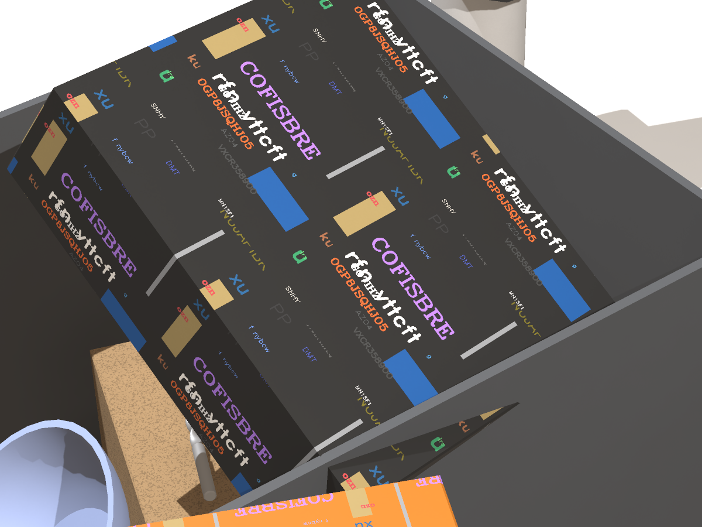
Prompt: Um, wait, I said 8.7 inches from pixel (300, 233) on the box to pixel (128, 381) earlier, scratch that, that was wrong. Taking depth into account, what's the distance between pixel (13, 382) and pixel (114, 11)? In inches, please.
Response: 17.6

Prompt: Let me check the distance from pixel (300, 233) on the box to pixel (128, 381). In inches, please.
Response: 7.9

